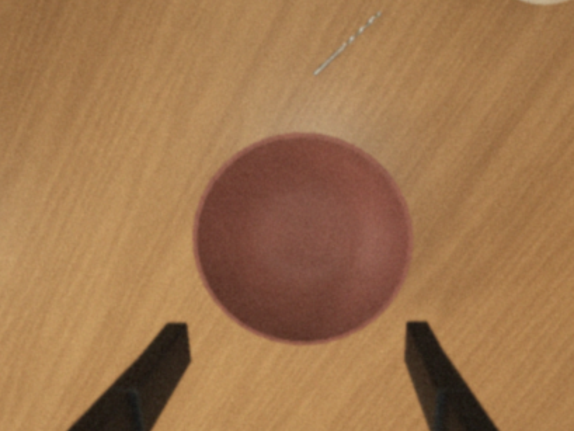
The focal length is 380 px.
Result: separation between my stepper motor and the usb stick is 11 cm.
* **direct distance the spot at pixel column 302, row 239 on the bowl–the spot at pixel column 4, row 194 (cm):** 22.2
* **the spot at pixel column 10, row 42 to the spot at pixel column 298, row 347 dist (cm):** 29.6
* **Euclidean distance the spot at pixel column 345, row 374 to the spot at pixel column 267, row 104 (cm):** 21.9
